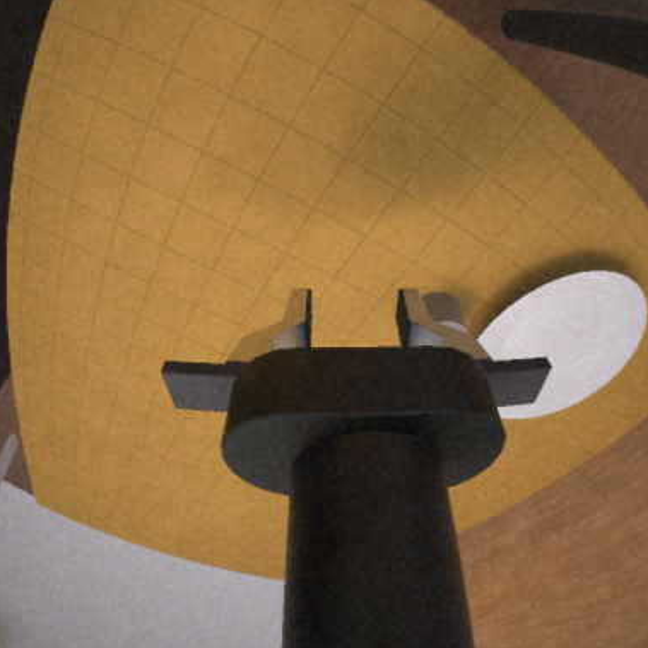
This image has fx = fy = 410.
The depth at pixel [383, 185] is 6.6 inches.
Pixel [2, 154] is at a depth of 13.1 inches.
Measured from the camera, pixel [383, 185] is 6.6 inches away.
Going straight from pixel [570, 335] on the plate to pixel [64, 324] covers 12.7 inches.
